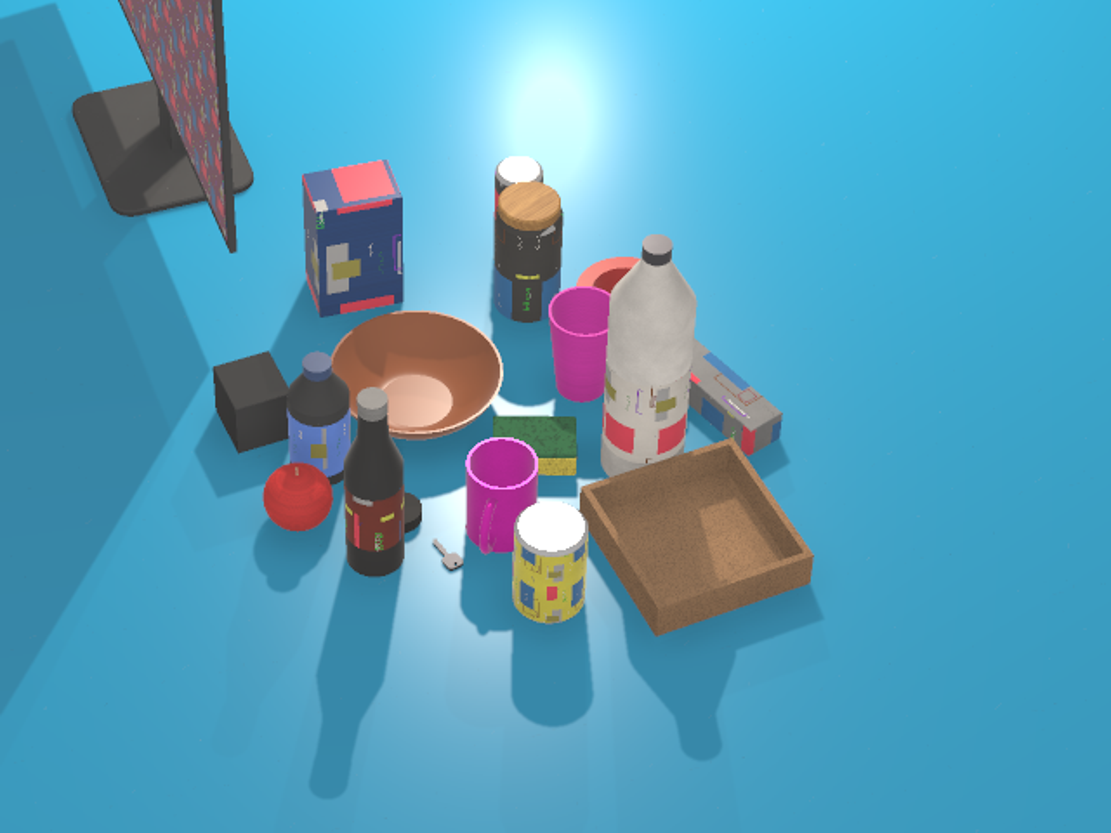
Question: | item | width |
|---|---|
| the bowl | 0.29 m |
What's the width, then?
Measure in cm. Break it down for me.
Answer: Physical span = 29.0 cm (your figure)
No estimate is needed, so the answer is 29.0 cm.
